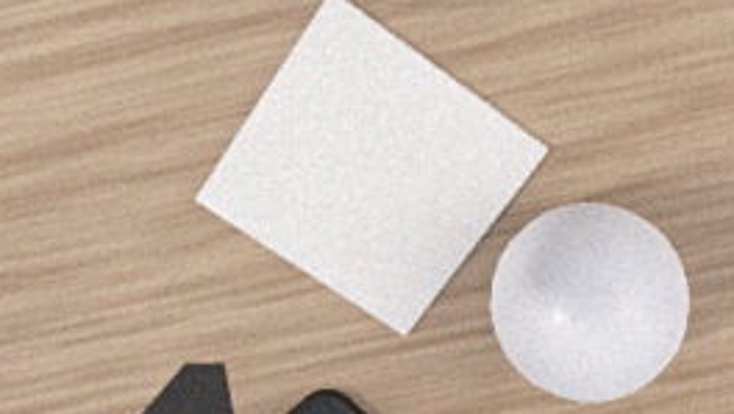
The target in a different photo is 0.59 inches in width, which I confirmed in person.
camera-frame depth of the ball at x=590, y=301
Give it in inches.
7.6
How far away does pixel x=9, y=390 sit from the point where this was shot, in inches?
11.8
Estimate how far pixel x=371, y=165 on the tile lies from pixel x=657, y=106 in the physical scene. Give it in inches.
3.5
